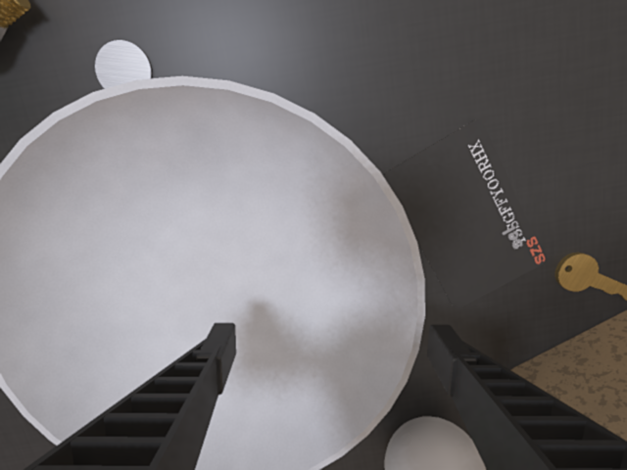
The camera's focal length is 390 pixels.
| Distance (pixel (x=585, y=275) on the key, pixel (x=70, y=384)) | 265 mm |
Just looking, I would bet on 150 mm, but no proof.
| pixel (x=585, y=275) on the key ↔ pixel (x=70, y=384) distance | 265 mm |
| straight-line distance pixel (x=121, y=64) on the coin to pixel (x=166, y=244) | 85 mm |
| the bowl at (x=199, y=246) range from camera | 195 mm |
